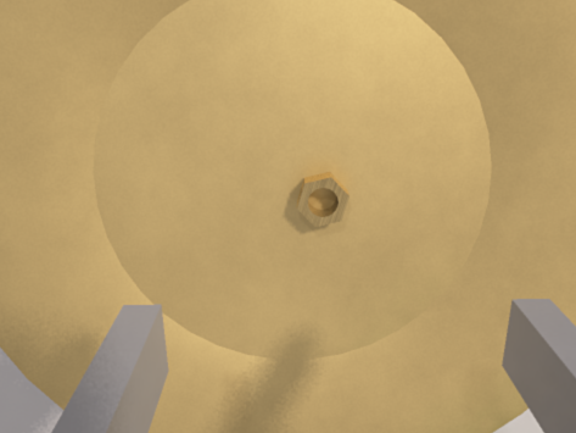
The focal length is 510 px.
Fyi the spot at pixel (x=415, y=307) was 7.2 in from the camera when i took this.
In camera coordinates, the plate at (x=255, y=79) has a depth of 6.3 in.
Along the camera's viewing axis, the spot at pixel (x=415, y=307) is 7.2 in out.
